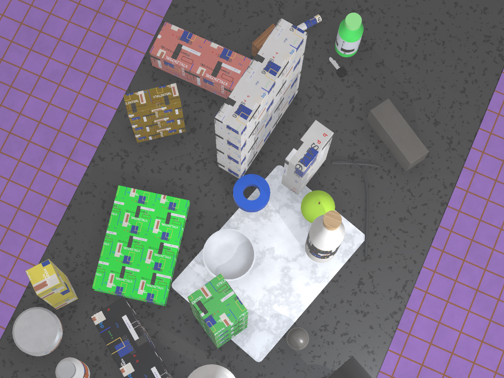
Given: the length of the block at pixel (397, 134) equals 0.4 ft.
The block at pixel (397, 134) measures 0.2 ft across.
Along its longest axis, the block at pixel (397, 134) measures 0.4 ft.
